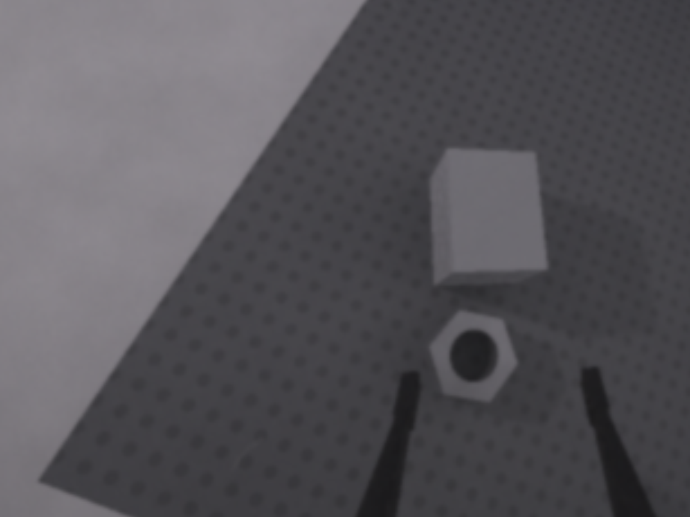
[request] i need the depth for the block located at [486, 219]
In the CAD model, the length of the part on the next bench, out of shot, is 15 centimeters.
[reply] 19.4 centimeters.
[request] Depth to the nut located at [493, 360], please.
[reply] 21.2 centimeters.
